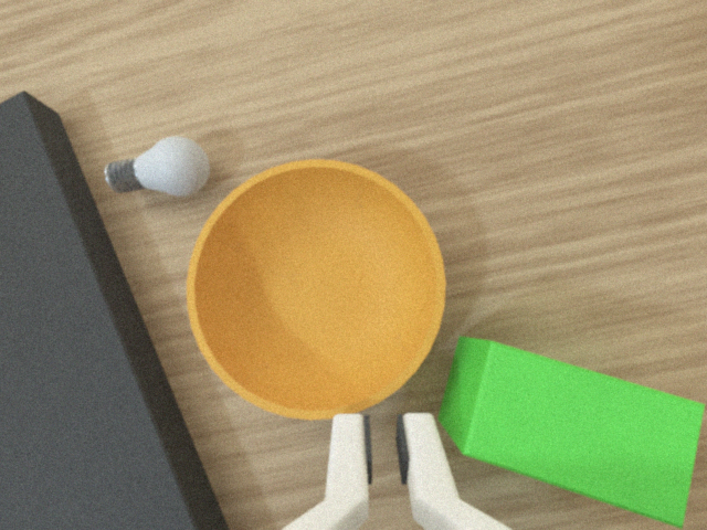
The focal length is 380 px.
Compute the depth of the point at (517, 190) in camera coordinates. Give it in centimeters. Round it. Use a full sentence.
The camera is separated from the point at (517, 190) by 17 centimeters.
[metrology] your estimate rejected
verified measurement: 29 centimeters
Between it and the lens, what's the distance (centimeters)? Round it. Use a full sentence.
Along the camera's viewing axis, the point at (517, 190) is 29 centimeters out.
